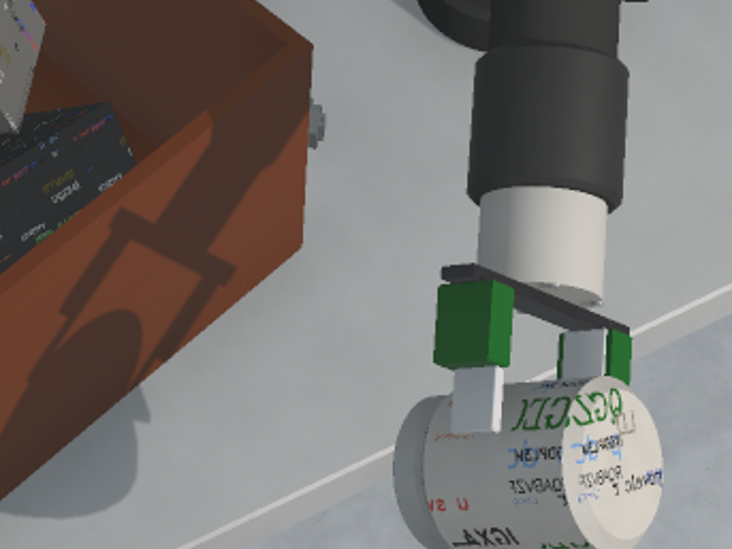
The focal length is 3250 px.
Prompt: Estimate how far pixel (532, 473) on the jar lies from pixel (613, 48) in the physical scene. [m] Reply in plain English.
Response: As the crow flies, pixel (532, 473) on the jar to pixel (613, 48) is 0.2 m.

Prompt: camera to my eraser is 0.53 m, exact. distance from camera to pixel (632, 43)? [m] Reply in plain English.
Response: Measured from the camera, pixel (632, 43) is 1.78 m away.

